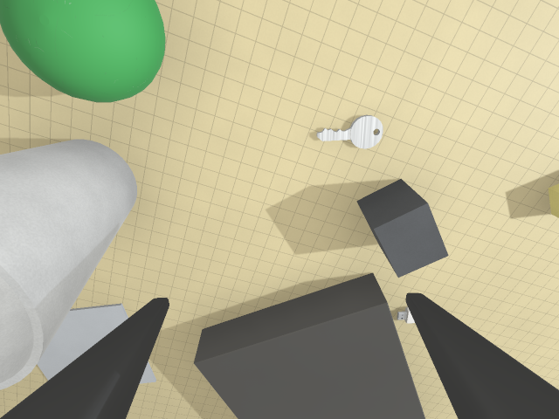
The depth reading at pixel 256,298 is 24.5 centimeters.
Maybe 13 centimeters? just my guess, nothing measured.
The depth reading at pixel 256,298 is 24.5 centimeters.
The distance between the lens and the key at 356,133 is 18.6 centimeters.
